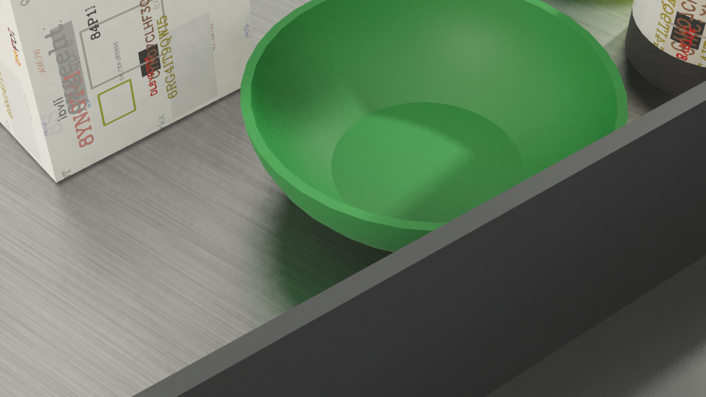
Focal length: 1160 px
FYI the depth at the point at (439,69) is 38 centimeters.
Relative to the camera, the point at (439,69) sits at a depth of 38 centimeters.
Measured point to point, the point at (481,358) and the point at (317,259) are 7 centimeters apart.
